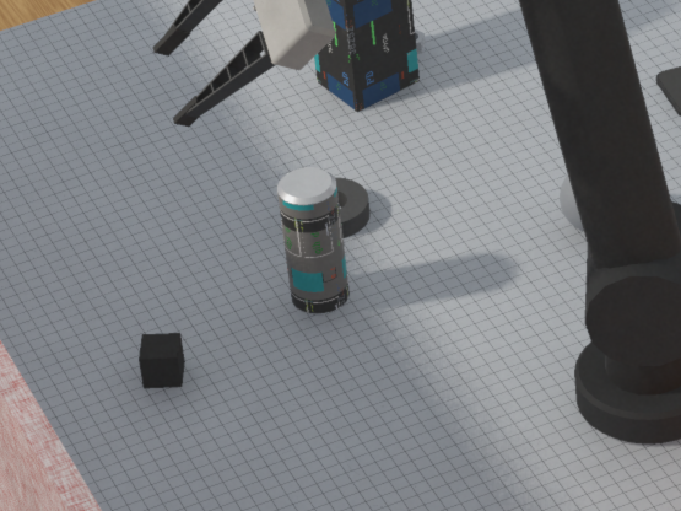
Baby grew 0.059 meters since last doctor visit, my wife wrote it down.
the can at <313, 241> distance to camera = 3.3 meters
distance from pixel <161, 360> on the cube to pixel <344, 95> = 0.44 meters
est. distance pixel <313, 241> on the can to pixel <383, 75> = 0.34 meters
